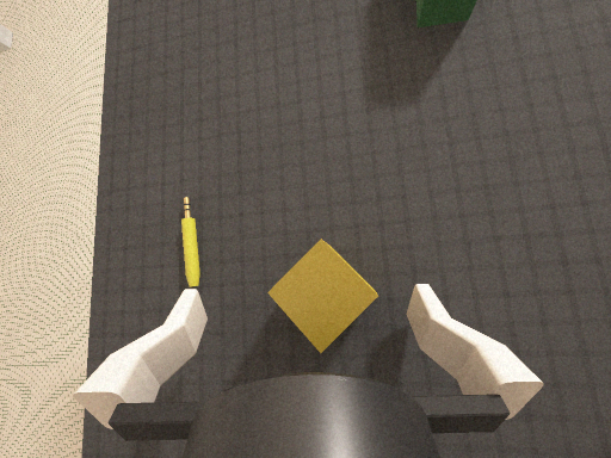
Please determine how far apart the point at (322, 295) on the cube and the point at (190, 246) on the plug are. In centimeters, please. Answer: Somewhere around 8.9 cm.
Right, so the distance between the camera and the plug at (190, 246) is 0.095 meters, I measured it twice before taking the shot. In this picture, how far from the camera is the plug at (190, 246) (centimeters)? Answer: The depth is 9.5 cm.
